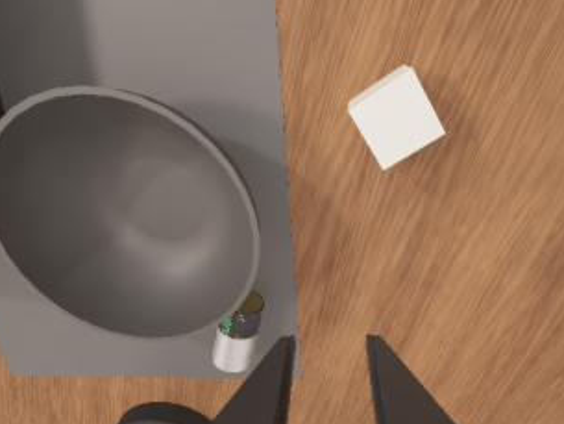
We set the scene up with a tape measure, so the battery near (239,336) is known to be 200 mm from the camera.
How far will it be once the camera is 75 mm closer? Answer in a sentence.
That comes to 125 mm.
